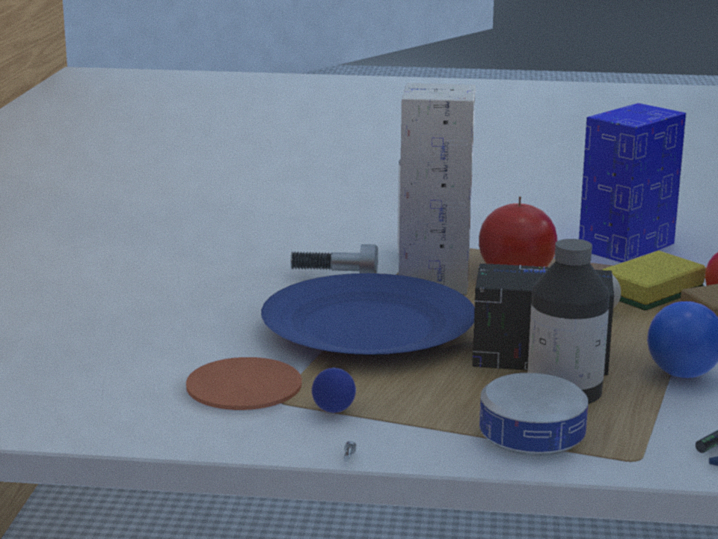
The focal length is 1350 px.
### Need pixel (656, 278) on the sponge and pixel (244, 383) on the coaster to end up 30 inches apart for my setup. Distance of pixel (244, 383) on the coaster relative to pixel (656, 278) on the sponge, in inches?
17.4

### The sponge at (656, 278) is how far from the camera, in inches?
52.9

